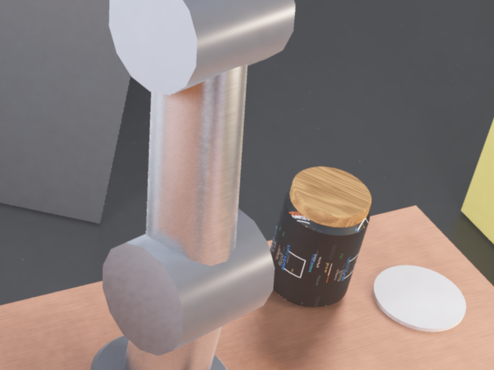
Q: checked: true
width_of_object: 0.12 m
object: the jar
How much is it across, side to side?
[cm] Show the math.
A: Actual size = 12.0 cm (given)
So the width is 12.0 cm.
